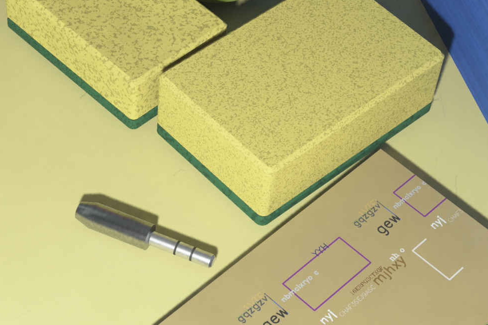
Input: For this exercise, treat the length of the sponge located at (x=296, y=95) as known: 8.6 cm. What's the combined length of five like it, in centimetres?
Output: 43
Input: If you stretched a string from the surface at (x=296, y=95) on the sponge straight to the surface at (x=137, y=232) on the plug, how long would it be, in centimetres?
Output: 6.7
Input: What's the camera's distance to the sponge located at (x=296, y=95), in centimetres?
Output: 42.5
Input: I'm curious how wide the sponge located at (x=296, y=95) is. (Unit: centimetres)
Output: 5.9
